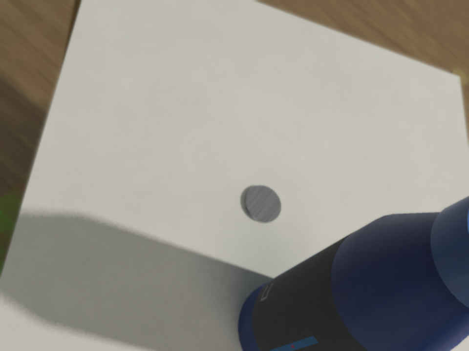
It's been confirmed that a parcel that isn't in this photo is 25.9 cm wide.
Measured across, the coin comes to 1.8 cm.
